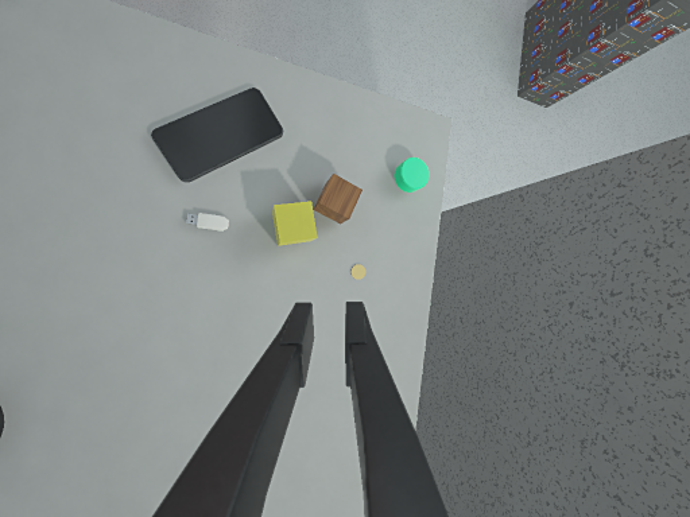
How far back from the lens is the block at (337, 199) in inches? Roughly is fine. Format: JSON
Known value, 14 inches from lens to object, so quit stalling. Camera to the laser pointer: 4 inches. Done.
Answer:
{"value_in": 14}
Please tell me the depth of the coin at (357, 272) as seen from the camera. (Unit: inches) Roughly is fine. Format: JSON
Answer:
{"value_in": 16}
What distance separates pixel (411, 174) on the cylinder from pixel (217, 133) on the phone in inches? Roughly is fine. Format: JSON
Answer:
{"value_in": 10}
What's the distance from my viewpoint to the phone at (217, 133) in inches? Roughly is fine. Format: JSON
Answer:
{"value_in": 14}
